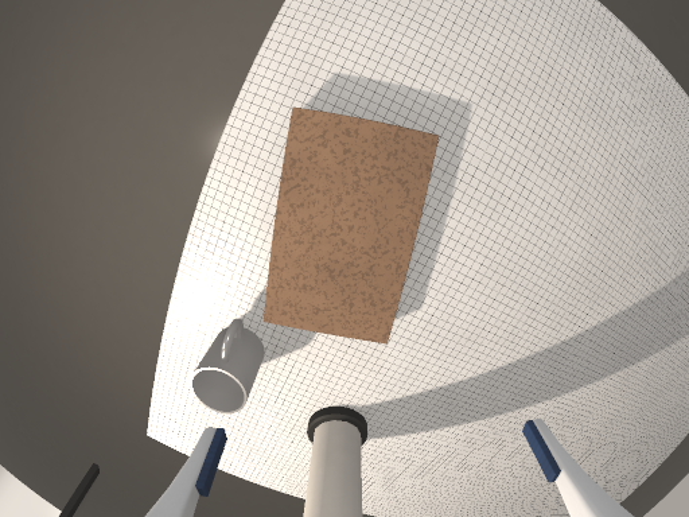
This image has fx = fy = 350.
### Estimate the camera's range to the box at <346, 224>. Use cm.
34

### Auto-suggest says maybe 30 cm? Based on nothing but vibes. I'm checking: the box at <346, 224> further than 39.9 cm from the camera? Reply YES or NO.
NO

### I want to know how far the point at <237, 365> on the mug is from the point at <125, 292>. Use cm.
124

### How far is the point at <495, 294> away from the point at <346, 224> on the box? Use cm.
21.6

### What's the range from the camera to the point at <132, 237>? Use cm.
121.4

